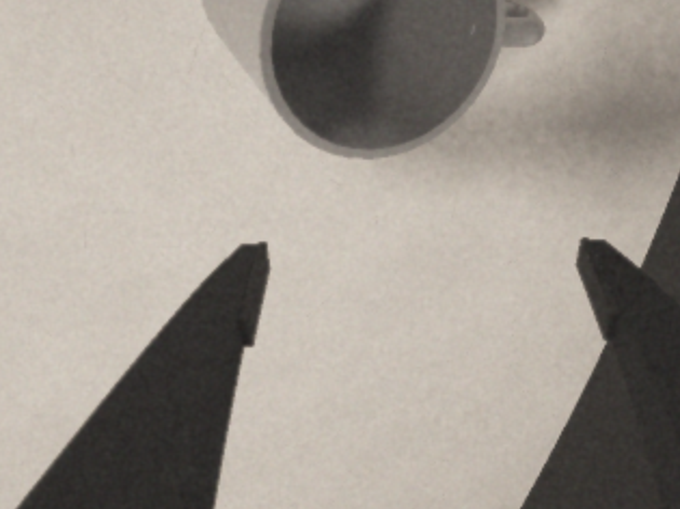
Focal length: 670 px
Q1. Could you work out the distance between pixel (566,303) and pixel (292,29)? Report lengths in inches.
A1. 10.3

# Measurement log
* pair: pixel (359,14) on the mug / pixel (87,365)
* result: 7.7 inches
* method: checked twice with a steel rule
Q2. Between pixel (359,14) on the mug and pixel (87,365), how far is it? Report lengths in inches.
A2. 7.7

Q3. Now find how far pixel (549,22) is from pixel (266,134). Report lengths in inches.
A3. 5.5

